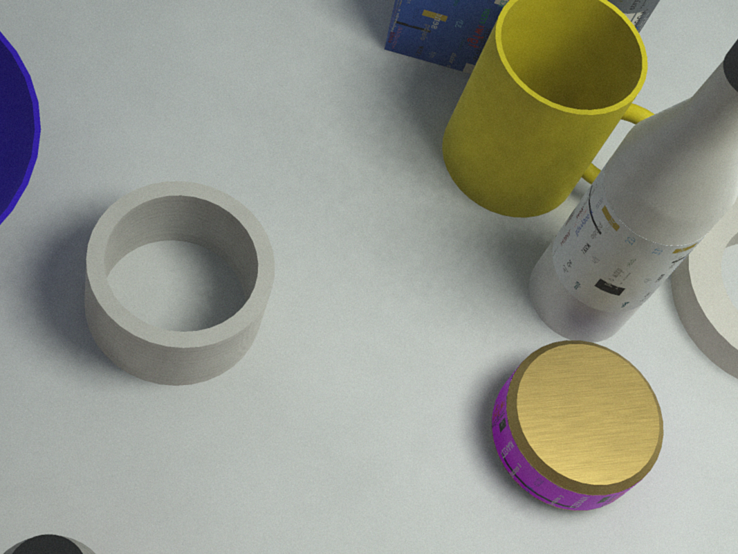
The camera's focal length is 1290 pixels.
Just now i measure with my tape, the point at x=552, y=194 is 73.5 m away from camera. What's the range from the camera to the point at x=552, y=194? I think there's been a mix-up: it looks like 73.5 centimetres, not 73.5 m.
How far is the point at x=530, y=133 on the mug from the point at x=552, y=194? About 6.5 centimetres apart.
